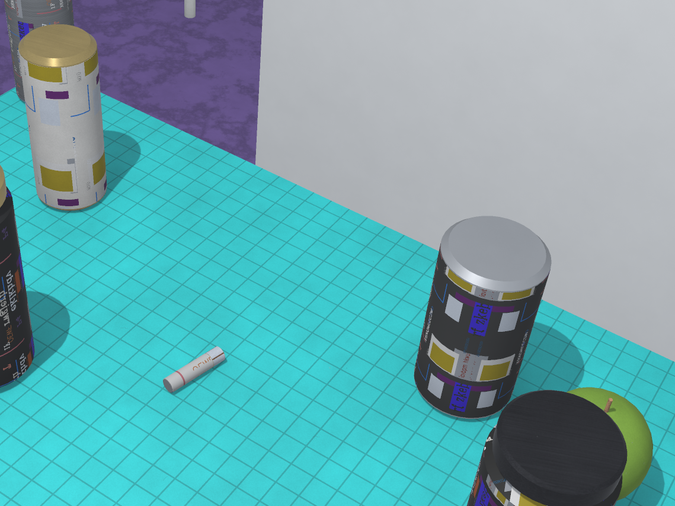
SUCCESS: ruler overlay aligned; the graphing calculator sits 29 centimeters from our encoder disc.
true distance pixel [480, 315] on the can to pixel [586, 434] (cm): 14
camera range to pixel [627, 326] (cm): 121
